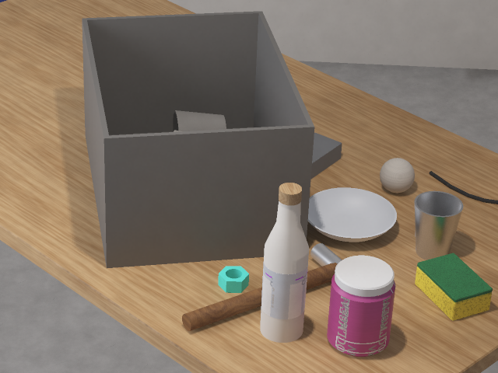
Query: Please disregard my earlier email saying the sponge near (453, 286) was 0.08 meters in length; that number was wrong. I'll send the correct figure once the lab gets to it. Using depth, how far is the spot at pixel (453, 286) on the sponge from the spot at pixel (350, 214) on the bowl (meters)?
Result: Straight line: 0.27 meters.
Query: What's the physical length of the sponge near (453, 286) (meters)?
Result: It's about 0.11 meters long.
